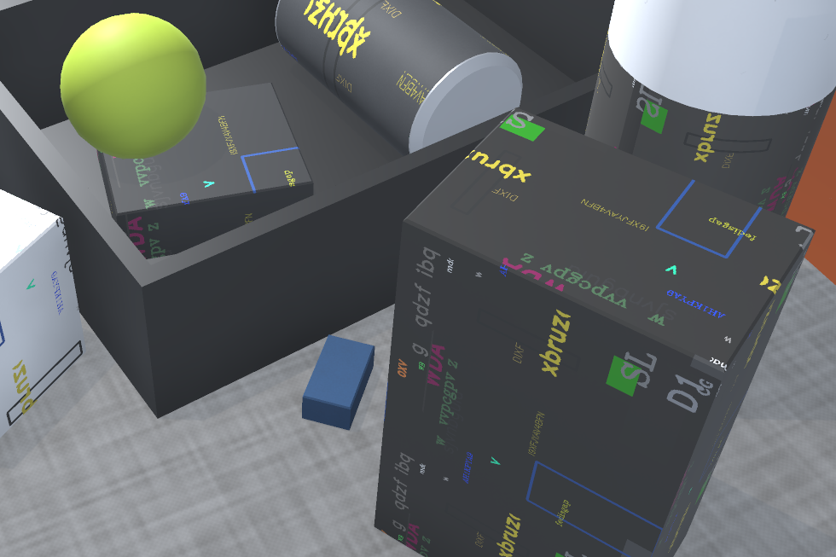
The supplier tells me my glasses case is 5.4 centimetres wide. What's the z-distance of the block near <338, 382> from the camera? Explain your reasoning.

True span: about 2.2 cm
Edge pixels: (313, 372), (363, 391)
Span in the image = sqrt((363 - 313)^2 + (391 - 372)^2) = 53 px
Focal length: about 1220 px
Distance from the camera = focal length * true span / span in the image = 1220 * 2.2 / 53 = 50.6 cm
